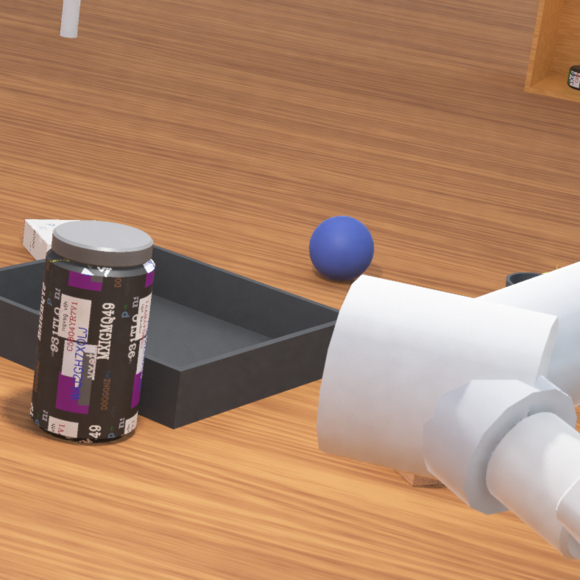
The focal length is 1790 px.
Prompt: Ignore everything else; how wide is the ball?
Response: Around 0.06m.

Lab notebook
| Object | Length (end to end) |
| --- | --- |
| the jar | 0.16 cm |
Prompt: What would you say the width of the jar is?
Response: Around 0.08m.

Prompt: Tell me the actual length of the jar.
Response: About 0.16m, going by the photo. Is 0.16 cm a typo?

